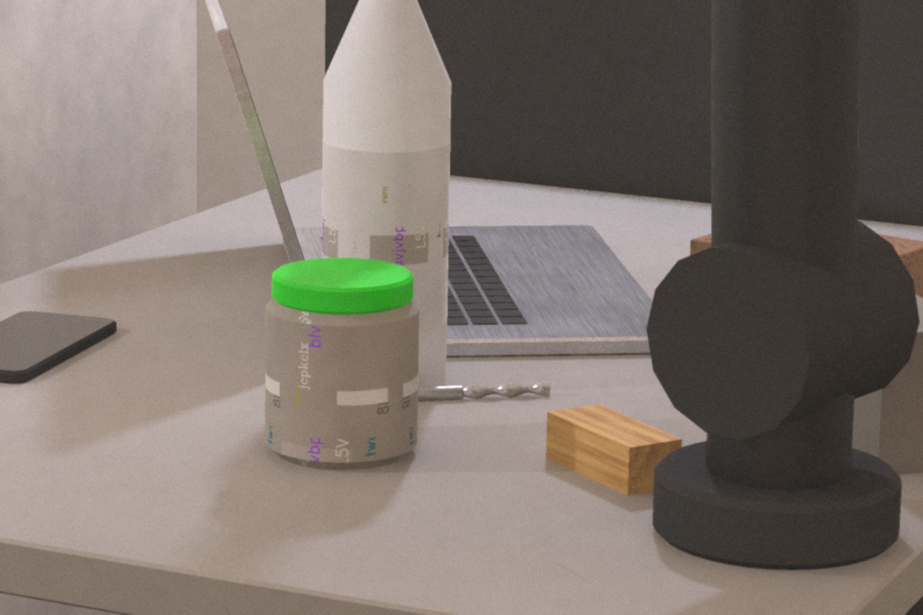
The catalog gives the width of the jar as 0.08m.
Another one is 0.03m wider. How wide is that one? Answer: 0.11m
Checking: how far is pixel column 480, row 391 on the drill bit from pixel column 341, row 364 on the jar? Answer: approximately 0.18m
